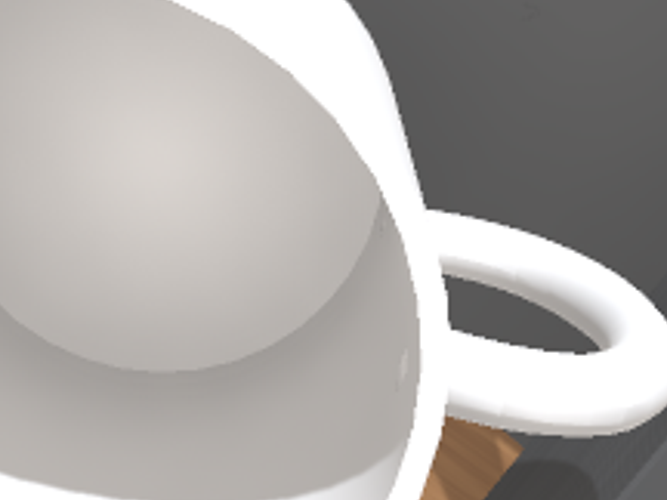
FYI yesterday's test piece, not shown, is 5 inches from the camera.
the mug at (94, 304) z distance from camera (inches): 10
